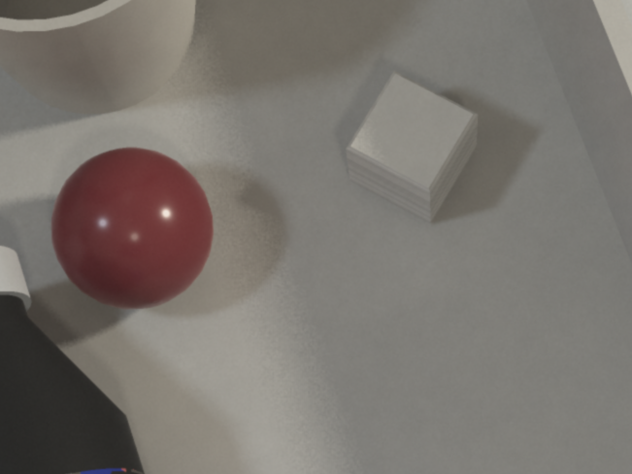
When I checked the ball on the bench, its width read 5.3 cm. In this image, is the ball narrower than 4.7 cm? no
